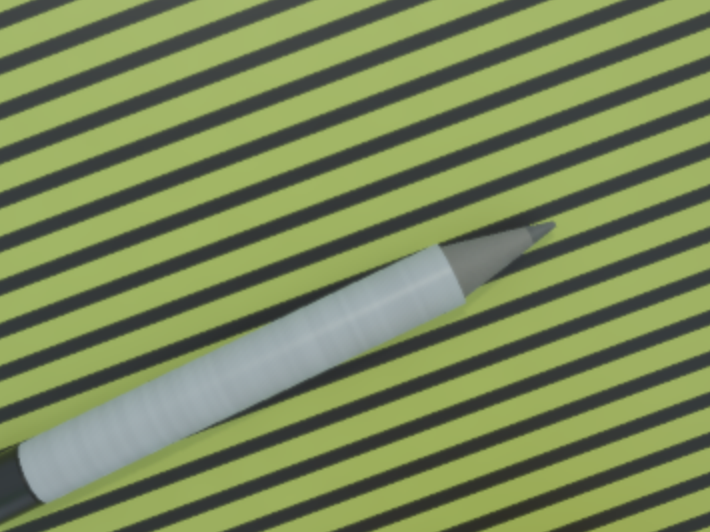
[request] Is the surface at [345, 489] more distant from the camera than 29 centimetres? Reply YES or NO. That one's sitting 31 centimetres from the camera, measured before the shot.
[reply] YES
